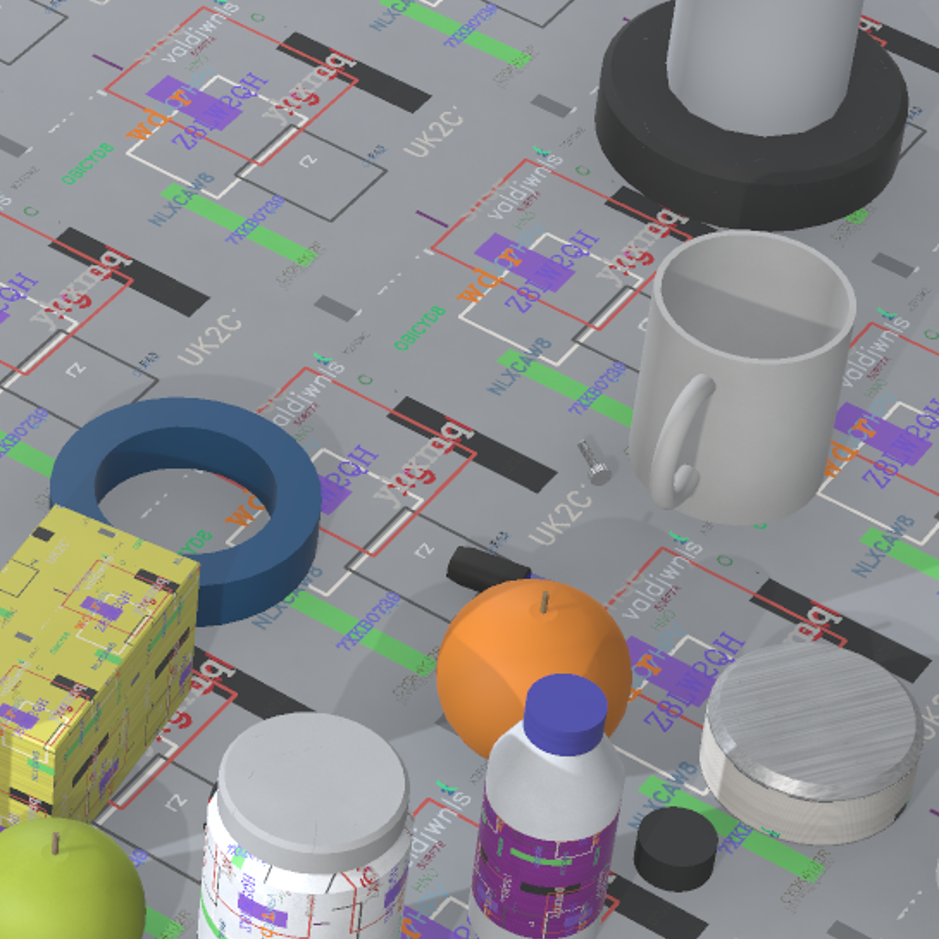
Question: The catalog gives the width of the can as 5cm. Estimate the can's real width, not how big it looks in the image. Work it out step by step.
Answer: Physical size = 5.0 cm (as stated)
So the width is 5.0 cm.
